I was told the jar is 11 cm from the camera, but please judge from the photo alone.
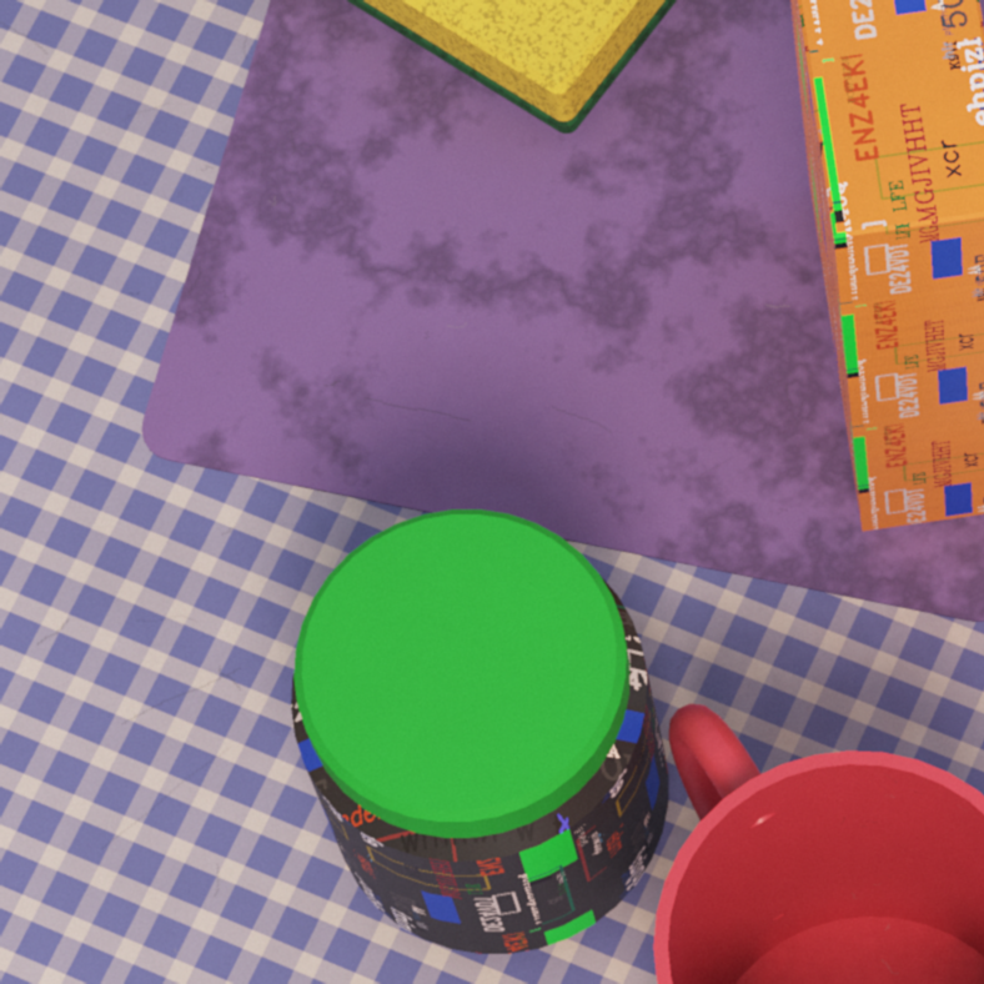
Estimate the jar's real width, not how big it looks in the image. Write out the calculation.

Distance ≈ 113.3 cm
Opposite edges: (314, 787), (647, 676)
Size in the image = √((647 - 314)² + (787 - 676)²) = 351 px
Focal length ≈ 5100 px
Real size = distance · size in the image / focal length = 113.3 · 351 / 5100 = 7.8 cm
